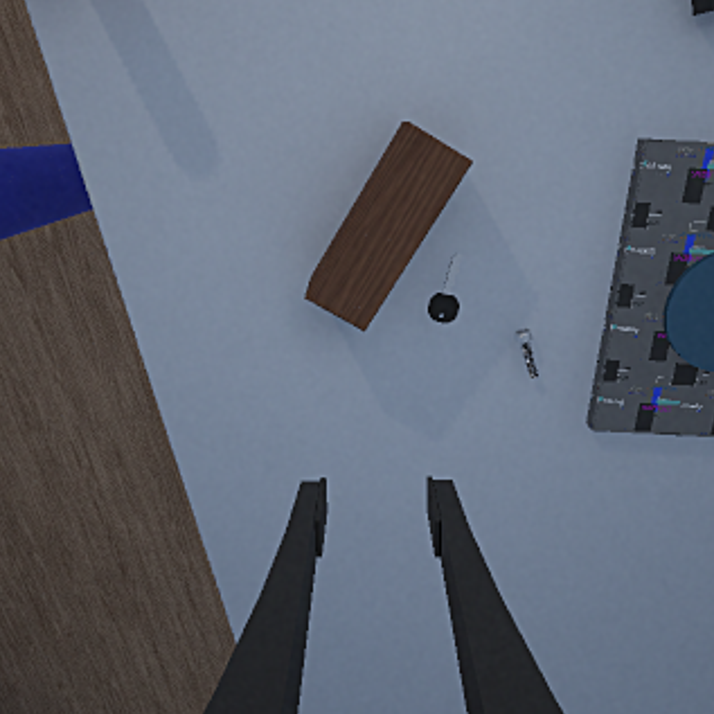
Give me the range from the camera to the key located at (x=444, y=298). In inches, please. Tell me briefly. Estimated at 14.7 inches.
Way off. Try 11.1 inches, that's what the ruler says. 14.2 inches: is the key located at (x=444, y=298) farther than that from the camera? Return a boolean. false
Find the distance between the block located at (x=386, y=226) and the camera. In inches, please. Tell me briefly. 9.1 inches from the camera.
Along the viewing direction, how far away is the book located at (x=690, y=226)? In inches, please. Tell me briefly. The depth is 10.3 inches.
